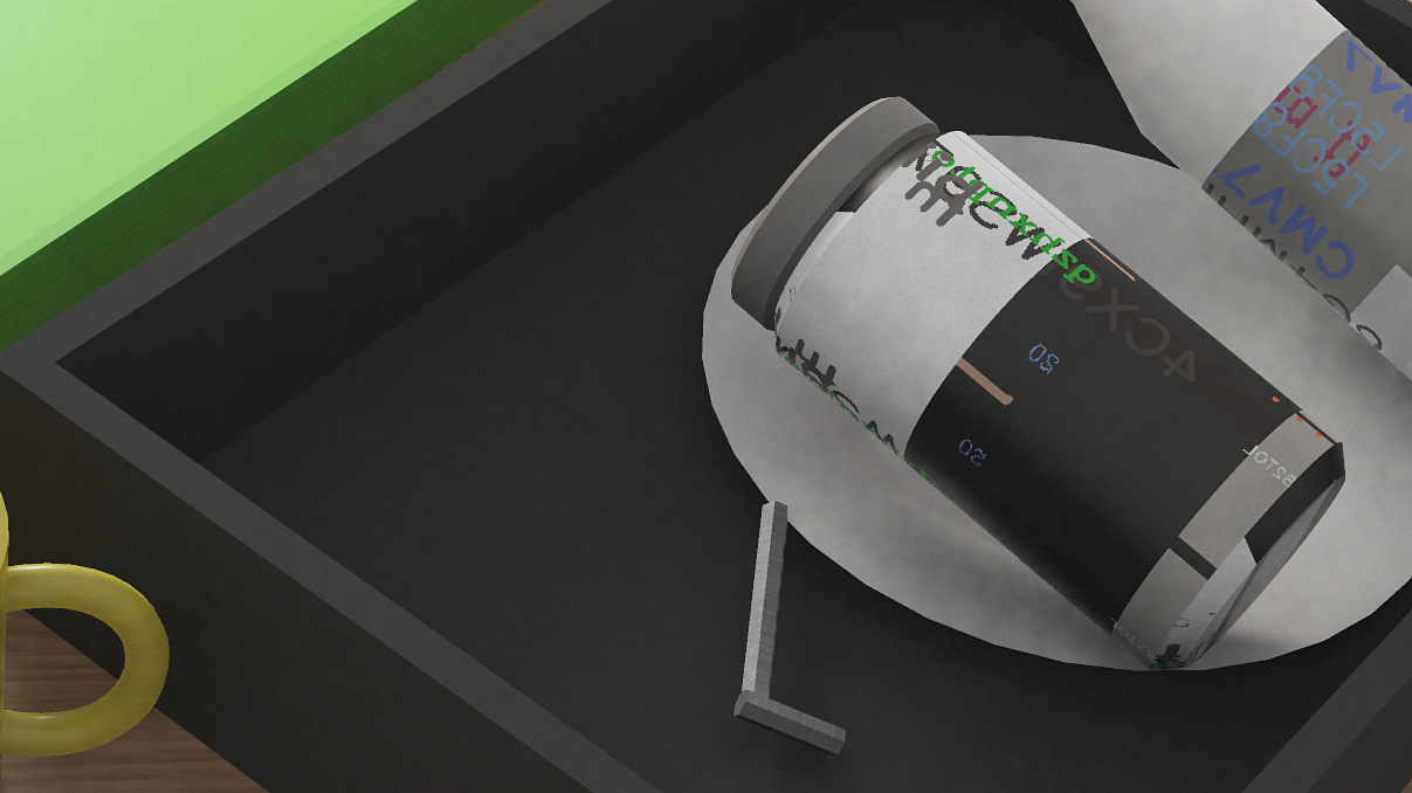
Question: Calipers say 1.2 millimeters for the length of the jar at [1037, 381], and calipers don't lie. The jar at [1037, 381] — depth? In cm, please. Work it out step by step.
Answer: 1.2 millimeters can't be right, so I'll go by the picture.
Physical size ≈ 15.6 cm
Endpoints: (790, 176), (1272, 578)
Size in the image = √((1272 - 790)² + (578 - 176)²) = 628 px
Focal length ≈ 3630 px
Distance = focal length · physical size / size in the image = 3630 · 15.6 / 628 = 90.2 cm
